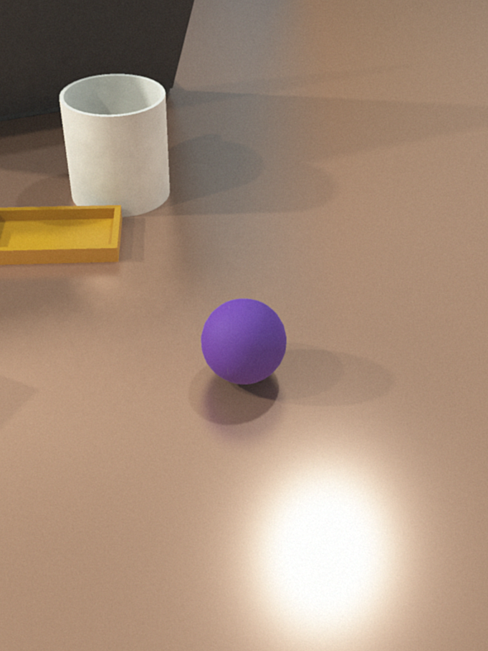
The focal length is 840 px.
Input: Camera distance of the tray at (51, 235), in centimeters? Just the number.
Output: 70.1
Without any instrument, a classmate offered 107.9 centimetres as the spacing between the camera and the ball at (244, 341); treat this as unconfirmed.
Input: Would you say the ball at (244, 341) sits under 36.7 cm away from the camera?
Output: no
